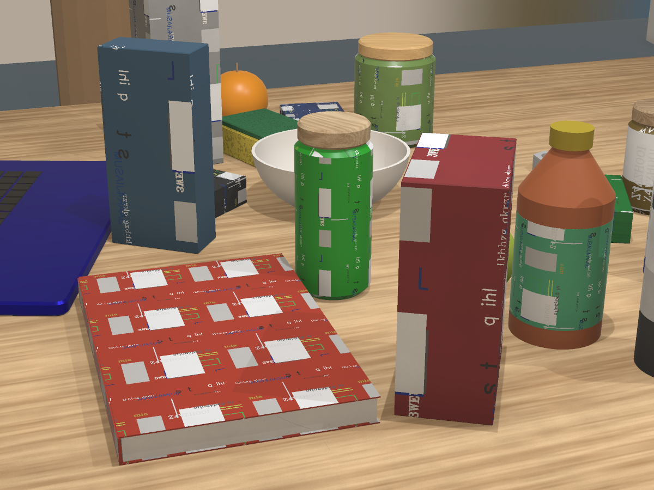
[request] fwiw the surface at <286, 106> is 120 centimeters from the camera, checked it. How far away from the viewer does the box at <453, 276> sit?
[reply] Around 62.4 centimeters.
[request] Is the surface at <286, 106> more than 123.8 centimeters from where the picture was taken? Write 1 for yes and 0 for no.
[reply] 0
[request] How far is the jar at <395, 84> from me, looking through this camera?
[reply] Around 111.4 centimeters.
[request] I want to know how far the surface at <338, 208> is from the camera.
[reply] Around 78 centimeters.
